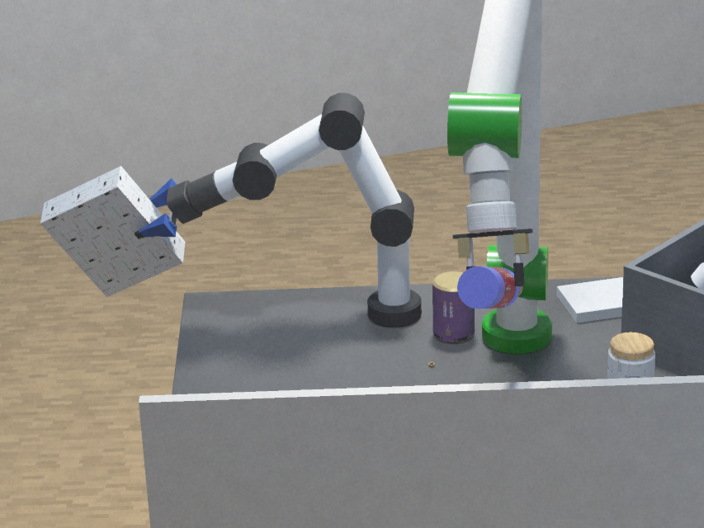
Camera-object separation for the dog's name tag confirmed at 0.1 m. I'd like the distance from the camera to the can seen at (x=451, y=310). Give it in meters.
3.3 m

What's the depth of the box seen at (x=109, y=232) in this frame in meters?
3.4 m

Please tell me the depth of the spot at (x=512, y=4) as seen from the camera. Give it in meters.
2.9 m

